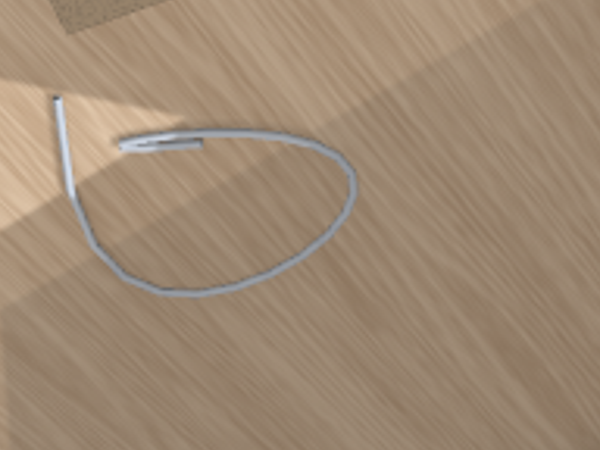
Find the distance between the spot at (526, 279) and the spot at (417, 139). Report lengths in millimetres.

84 mm

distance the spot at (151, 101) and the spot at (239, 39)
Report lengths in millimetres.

42 mm

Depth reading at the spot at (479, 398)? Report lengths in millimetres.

525 mm

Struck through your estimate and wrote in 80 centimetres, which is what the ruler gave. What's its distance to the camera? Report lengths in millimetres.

800 mm

